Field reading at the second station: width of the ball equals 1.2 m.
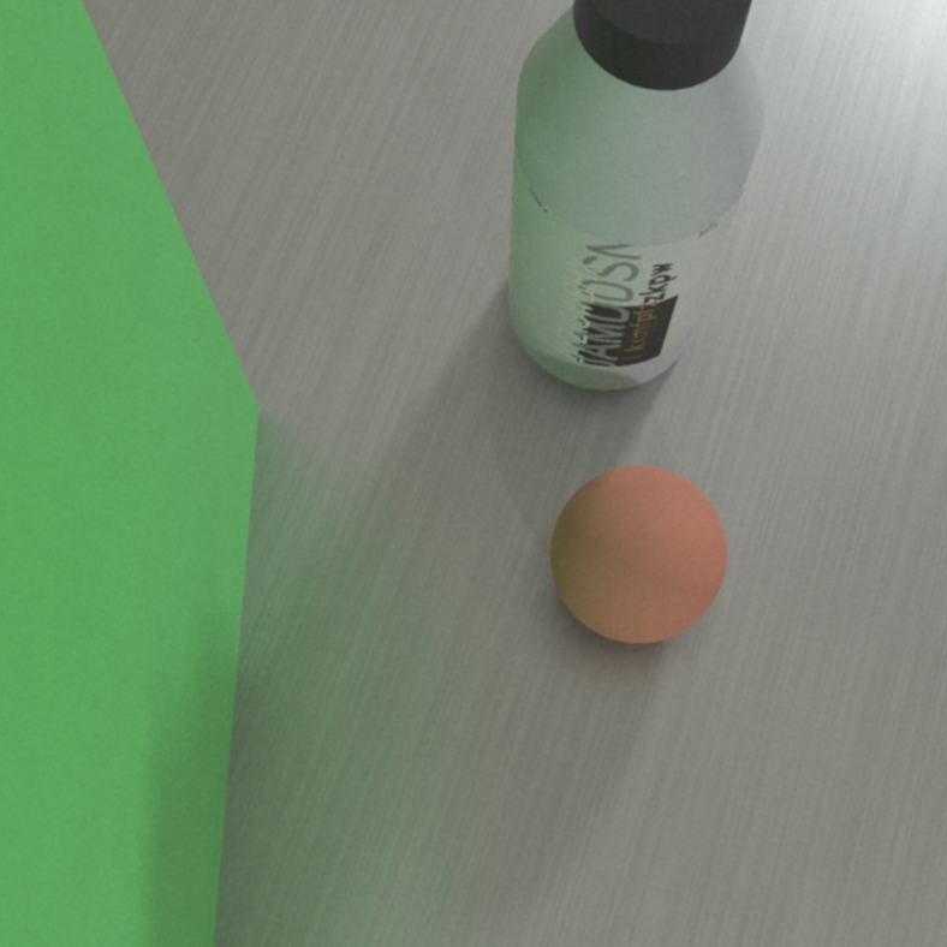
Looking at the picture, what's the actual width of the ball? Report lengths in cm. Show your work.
1.2 m can't be right, so I'll go by the picture.
Distance ~ 29.0 cm
Endpoints: (551, 554), (726, 554)
Apparent size = 726 - 551 = 175 px
Focal length ~ 1340 px
Physical size = distance * apparent size / focal length = 29.0 * 175 / 1340 = 3.8 cm
